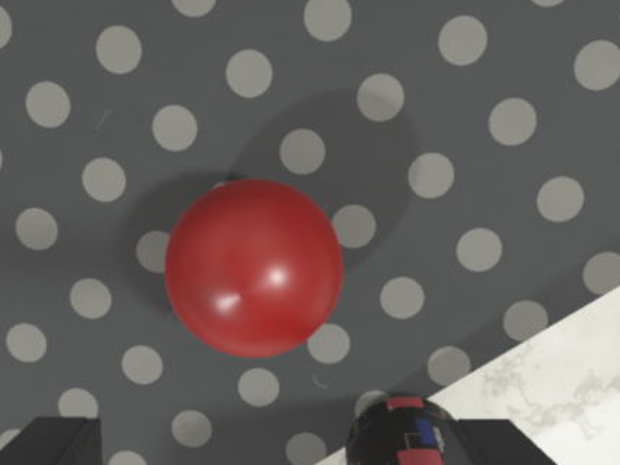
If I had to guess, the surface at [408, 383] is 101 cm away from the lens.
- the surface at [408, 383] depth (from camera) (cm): 29
